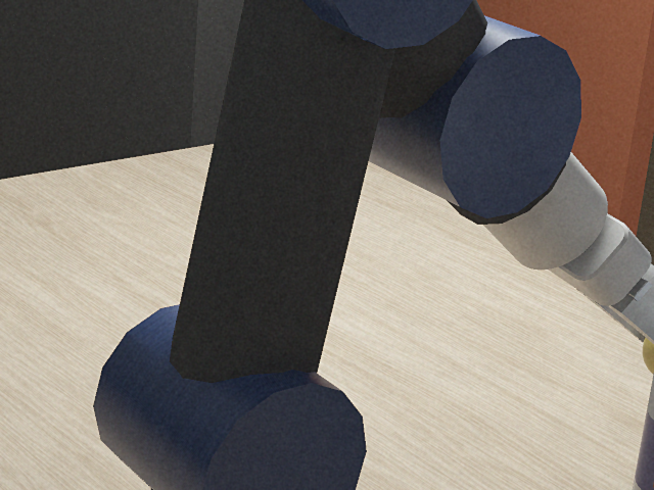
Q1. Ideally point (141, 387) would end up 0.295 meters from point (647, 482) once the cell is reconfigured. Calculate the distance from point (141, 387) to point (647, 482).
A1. Point (141, 387) and point (647, 482) are 0.338 meters apart.

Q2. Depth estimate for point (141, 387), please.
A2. The z-distance from the camera to point (141, 387) is 0.805 meters.

